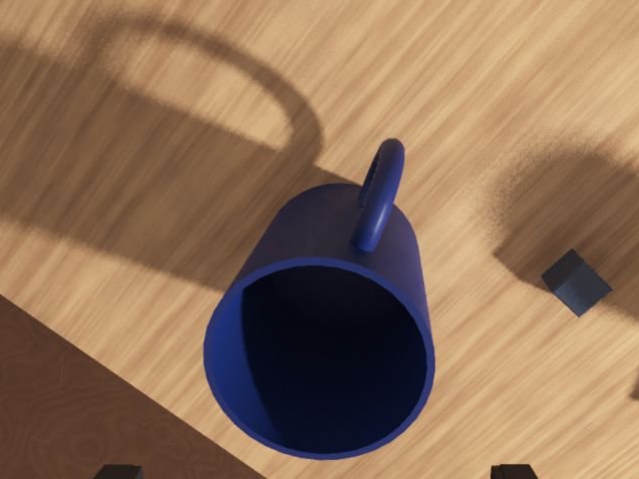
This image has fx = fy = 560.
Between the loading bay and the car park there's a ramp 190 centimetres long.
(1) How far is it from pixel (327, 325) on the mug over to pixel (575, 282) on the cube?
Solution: 13.3 centimetres
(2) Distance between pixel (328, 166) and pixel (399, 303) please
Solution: 8.3 centimetres
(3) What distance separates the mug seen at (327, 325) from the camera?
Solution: 31.3 centimetres
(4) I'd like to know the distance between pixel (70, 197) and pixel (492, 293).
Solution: 23.4 centimetres
